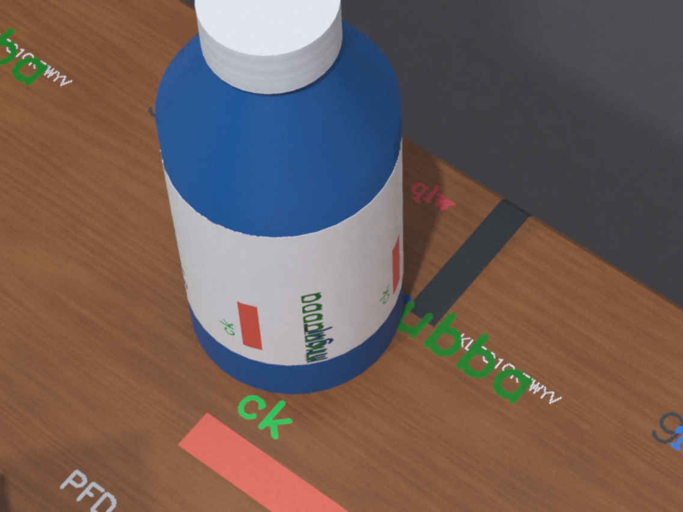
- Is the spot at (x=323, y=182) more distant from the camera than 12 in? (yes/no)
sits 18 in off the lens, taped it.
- Yes
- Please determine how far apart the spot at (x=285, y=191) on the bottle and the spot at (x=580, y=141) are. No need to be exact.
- Approx. 22 in
